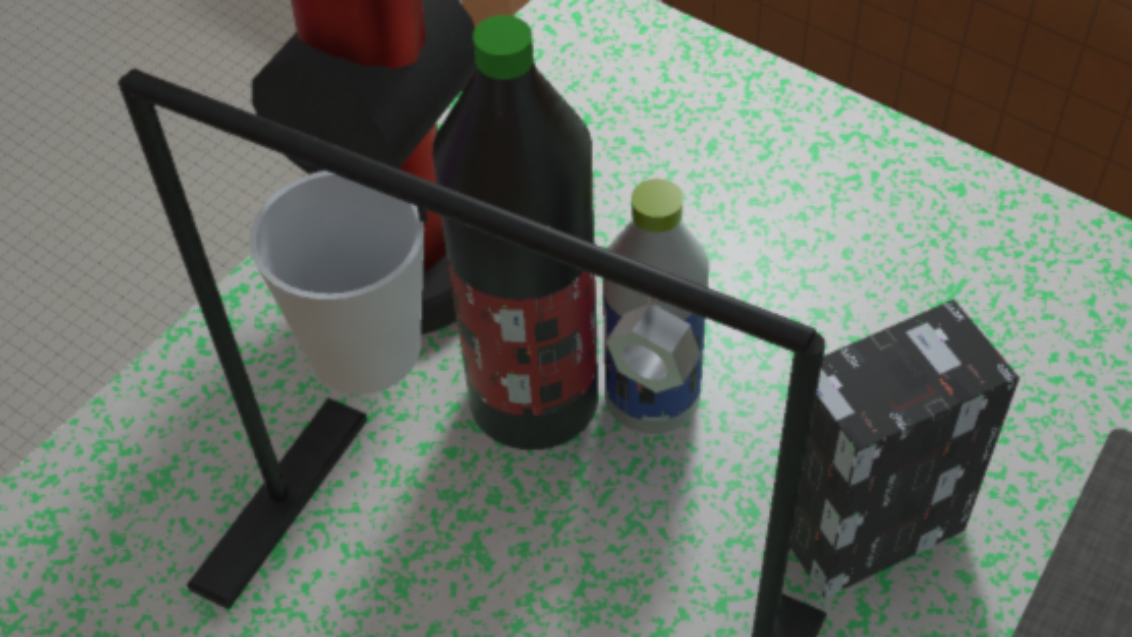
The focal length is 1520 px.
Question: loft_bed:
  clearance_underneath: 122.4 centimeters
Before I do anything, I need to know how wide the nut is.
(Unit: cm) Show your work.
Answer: Distance ~ 62.8 cm
Endpoints: (617, 326), (691, 370)
Span in the image = sqrt((691 - 617)**2 + (370 - 326)**2) = 86 px
Real span = distance * span in the image / focal length = 62.8 * 86 / 1520 = 3.6 cm
